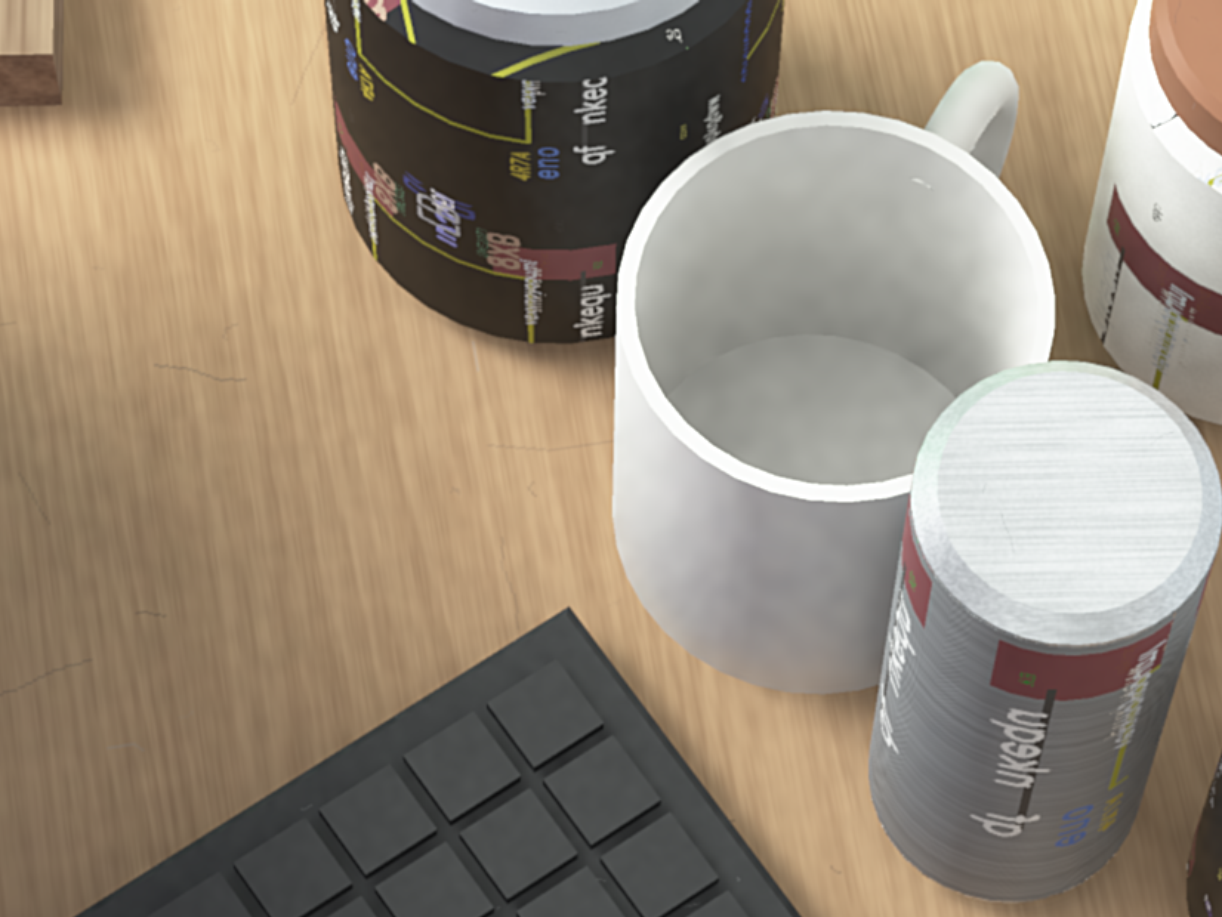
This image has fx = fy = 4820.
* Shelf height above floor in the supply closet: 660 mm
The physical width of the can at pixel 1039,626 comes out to 51 mm.
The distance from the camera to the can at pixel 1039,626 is 804 mm.
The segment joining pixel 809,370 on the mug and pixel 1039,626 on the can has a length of 172 mm.
